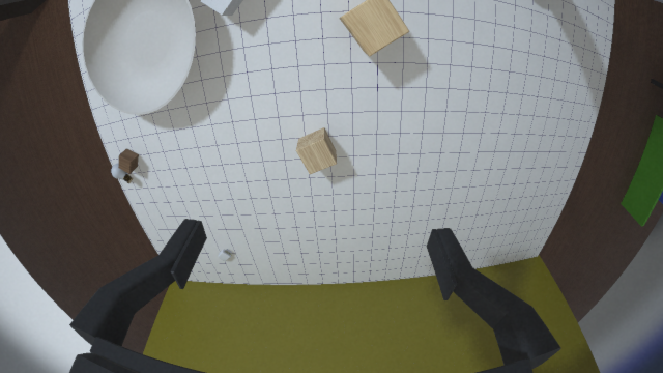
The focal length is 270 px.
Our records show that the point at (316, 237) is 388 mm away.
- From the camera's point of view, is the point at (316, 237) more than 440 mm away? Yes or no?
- no
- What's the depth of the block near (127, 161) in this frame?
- roughly 285 mm
